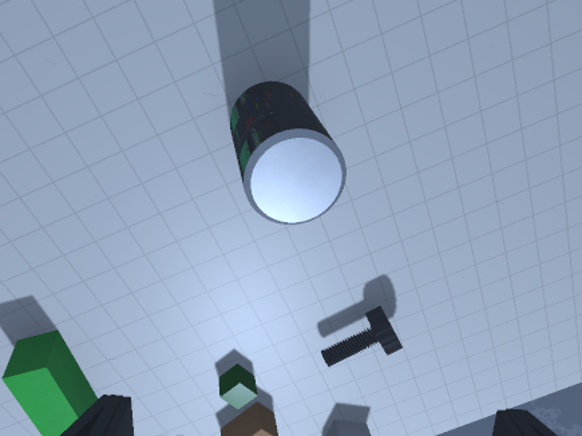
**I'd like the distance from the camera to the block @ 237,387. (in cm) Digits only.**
53.5

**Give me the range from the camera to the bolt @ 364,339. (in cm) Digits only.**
53.4

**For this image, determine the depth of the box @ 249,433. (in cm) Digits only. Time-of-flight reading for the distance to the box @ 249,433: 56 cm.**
56

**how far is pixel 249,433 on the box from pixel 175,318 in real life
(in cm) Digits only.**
16.1

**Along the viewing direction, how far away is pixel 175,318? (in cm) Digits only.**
51.1

